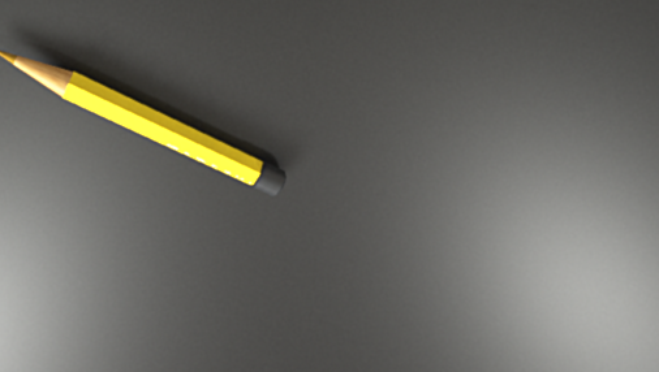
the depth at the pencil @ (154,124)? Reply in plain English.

Along the camera's viewing axis, the pencil @ (154,124) is 23.8 centimeters out.

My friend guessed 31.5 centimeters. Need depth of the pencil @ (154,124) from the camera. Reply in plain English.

The camera is separated from the pencil @ (154,124) by 23.8 centimeters.

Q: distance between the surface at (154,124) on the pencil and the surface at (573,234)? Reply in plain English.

Taking depth into account, the surface at (154,124) on the pencil and the surface at (573,234) are 17.8 centimeters apart.

